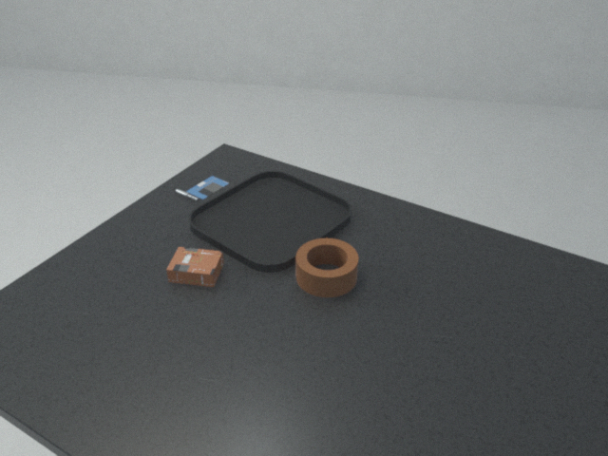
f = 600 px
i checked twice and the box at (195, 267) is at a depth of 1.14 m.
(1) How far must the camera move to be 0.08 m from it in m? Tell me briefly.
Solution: Going by the figure you gave, it's 1.06 m.
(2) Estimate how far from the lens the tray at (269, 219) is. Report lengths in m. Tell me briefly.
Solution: The camera is 1.32 m from the tray at (269, 219).
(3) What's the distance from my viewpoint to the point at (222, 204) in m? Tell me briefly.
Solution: 1.36 m.
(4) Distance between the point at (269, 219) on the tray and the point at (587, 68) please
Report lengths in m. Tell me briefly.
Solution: Straight line: 3.28 m.
